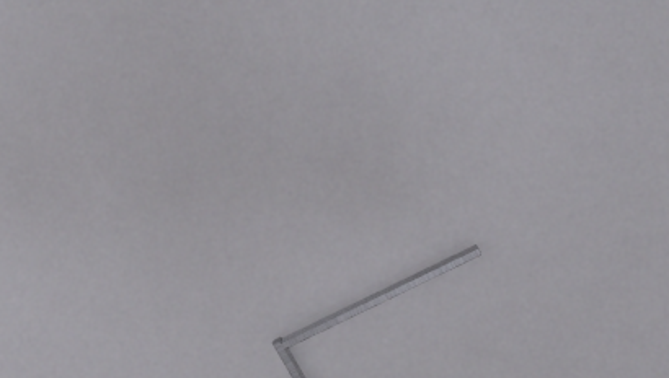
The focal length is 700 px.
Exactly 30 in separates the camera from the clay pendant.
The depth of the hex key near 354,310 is 8 in.
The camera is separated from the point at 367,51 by 8 in.
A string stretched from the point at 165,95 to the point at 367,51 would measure 2 in.
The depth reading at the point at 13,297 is 8 in.
